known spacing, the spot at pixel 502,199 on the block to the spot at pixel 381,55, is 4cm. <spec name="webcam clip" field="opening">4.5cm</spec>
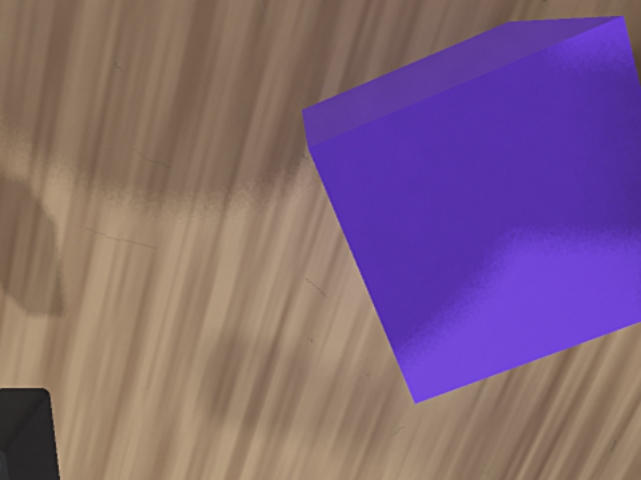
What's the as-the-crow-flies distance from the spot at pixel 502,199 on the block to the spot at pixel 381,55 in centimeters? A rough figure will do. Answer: 4cm
